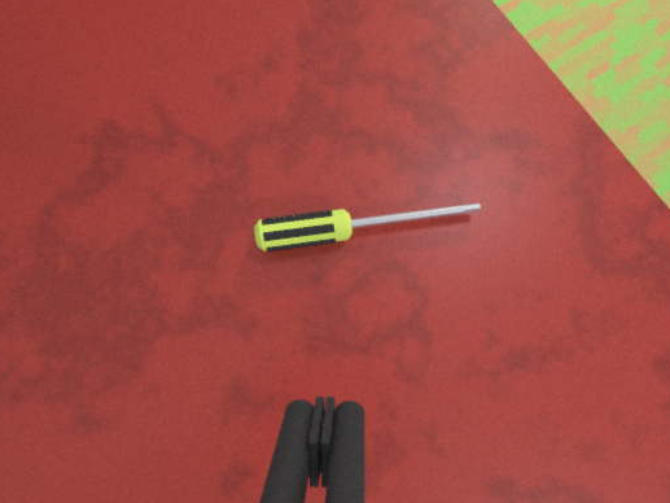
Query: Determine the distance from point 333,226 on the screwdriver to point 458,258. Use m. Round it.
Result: 0.08
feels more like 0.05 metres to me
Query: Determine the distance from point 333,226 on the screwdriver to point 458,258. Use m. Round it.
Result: 0.08
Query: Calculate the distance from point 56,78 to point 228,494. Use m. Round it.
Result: 0.27
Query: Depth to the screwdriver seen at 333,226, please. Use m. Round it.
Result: 0.24
